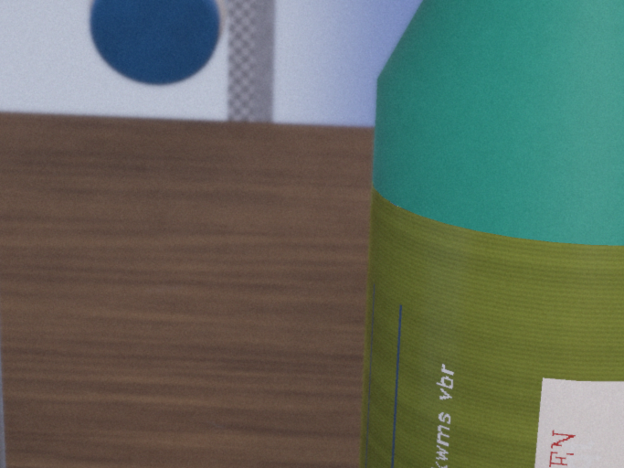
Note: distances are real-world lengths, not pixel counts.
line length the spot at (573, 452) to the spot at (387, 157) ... 4.9cm
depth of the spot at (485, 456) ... 17.2cm
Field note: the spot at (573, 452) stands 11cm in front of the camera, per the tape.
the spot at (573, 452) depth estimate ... 11cm
